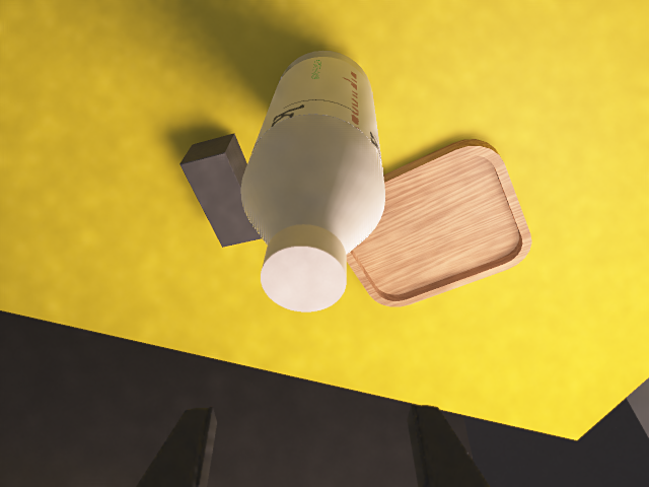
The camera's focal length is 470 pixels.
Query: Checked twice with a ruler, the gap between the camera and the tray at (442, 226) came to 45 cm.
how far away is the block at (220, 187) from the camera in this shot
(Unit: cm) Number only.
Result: 39.3
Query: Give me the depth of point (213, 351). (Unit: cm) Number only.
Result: 57.6
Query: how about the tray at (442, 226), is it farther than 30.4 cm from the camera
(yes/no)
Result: yes
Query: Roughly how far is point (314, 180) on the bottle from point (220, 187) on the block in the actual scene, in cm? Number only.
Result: 19
